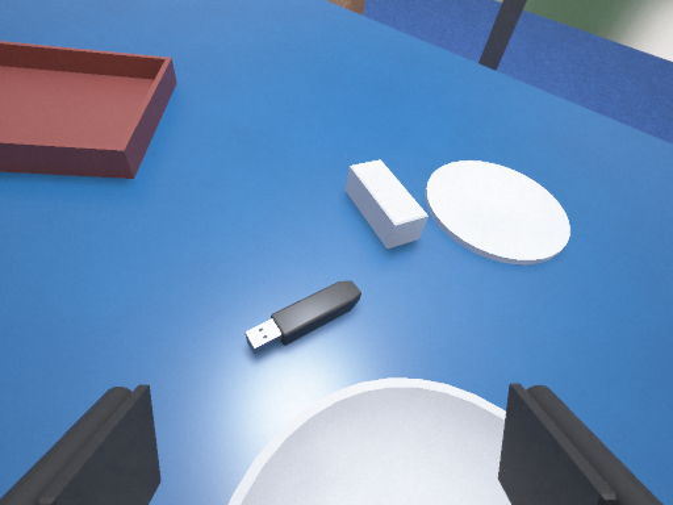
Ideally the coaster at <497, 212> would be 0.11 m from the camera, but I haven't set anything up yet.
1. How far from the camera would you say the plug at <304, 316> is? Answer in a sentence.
The plug at <304, 316> sits 0.151 m from the camera.
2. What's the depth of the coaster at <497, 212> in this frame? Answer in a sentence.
The coaster at <497, 212> has a depth from the camera of 0.218 m.
